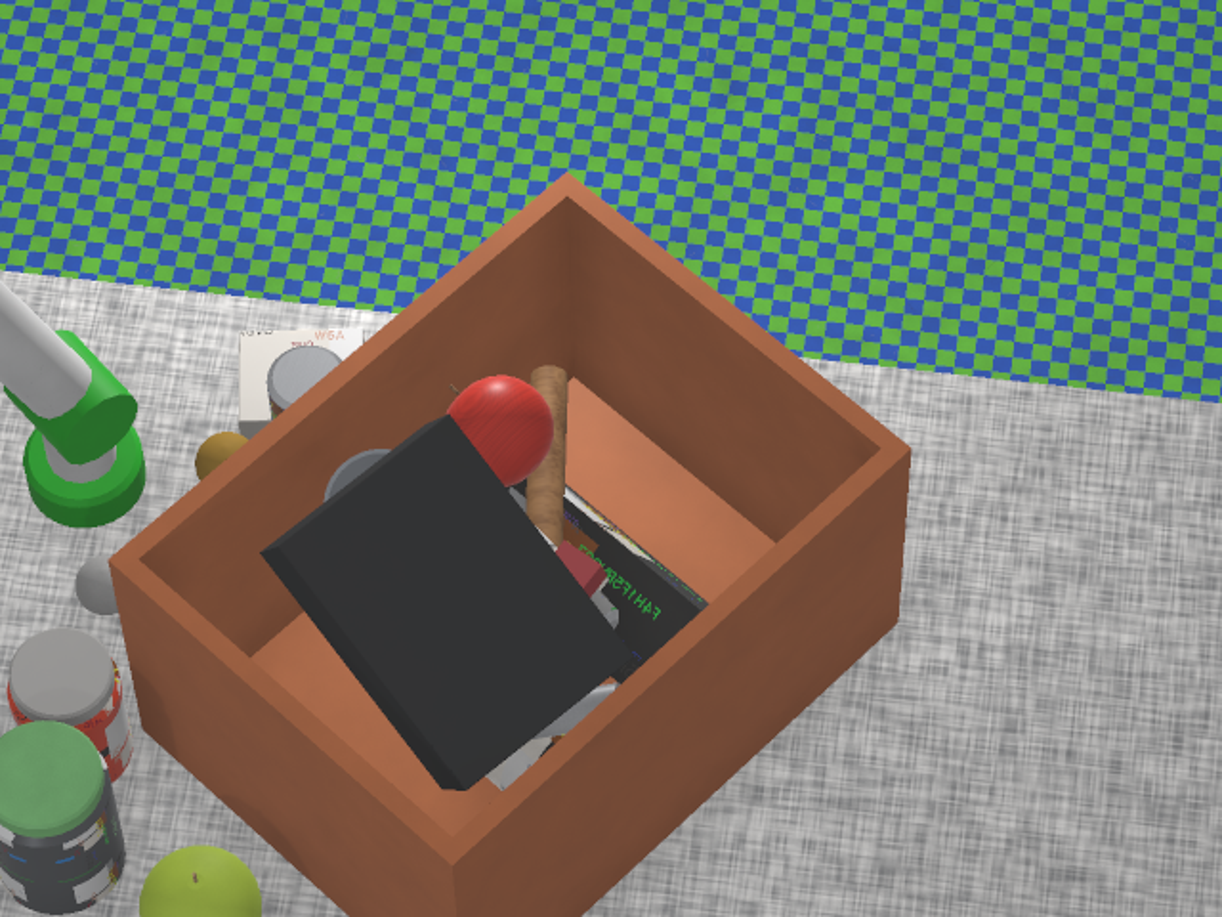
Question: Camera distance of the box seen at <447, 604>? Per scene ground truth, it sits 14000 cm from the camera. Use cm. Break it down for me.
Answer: 14000 cm can't be right, so I'll go by the picture.
Real span ≈ 18.6 cm
Edge pixels: (353, 482), (543, 728)
Span in the image = √((543 − 353)² + (728 − 482)²) = 311 px
Focal length ≈ 4810 px
Depth = focal length × real span / span in the image = 4810 × 18.6 / 311 = 287.7 cm
